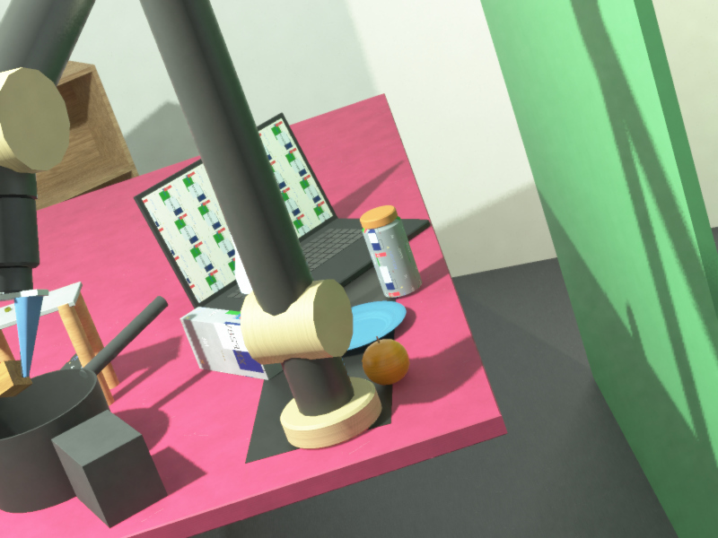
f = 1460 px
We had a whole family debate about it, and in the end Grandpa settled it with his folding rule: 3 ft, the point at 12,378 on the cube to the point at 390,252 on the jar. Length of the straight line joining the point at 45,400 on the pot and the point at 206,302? approx. 1.4 ft
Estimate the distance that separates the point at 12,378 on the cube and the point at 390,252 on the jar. 3 ft
